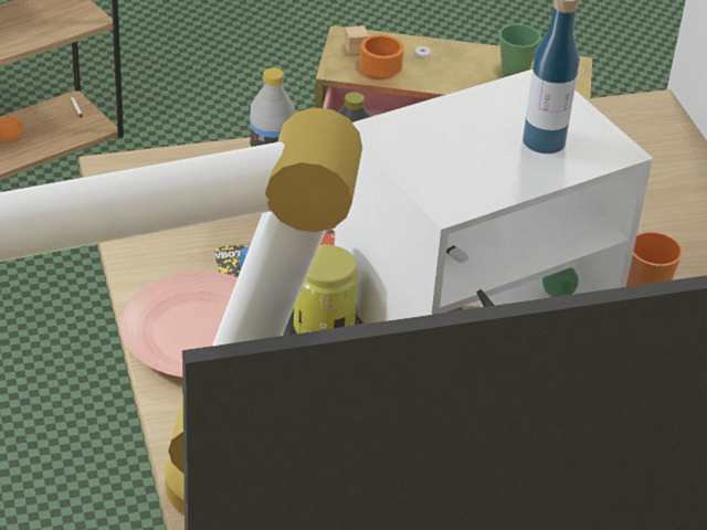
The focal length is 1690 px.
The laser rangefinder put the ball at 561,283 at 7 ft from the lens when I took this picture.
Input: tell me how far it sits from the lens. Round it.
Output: 7 ft.
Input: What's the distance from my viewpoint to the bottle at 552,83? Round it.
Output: Roughly 6 ft.
